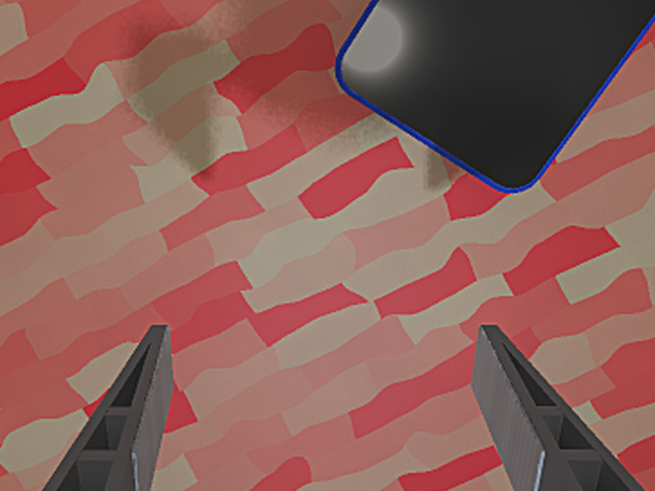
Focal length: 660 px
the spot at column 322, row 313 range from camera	23 centimetres.
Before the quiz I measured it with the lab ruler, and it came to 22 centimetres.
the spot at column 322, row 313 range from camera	22 centimetres.
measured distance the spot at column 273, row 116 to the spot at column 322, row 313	6.7 centimetres.
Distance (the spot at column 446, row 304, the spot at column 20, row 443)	15.6 centimetres.
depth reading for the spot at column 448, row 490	23.7 centimetres.
